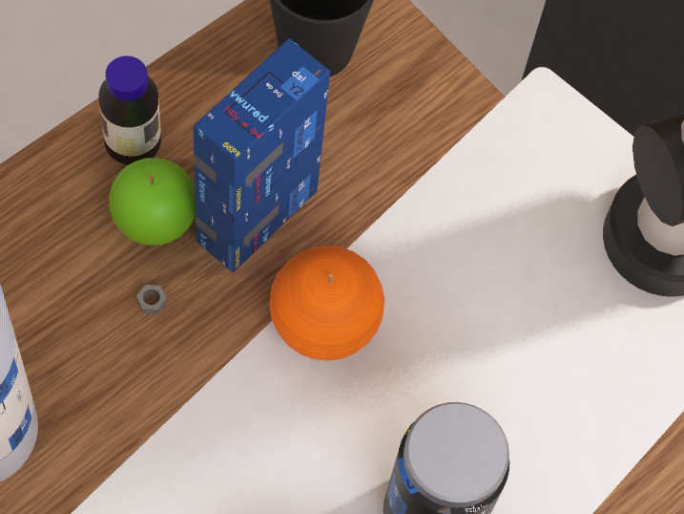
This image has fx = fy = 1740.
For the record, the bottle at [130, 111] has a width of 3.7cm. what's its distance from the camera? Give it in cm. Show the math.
True size ~ 3.7 cm, as given
Edges: (100, 113), (159, 106)
Size in the image = sqrt((159 - 100)**2 + (113 - 106)**2) = 59 px
Depth = focal length * true size / size in the image = 1740 * 3.7 / 59 = 109.1 cm
